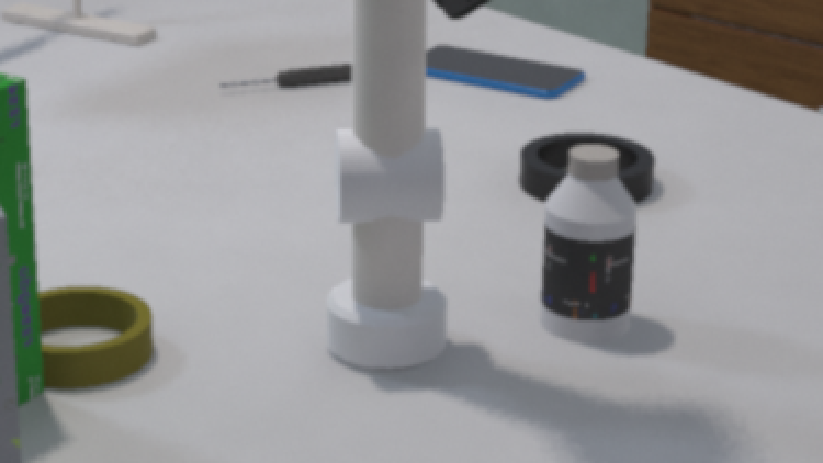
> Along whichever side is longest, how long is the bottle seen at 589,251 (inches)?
4.8 inches
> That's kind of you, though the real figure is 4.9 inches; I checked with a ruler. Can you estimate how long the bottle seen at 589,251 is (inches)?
4.9 inches
